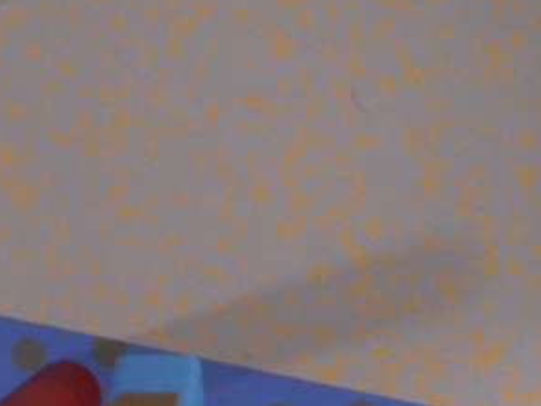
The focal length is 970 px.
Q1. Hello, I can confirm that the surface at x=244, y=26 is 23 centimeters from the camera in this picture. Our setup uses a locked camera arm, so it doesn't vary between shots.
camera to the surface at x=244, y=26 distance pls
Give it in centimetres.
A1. 23 centimeters

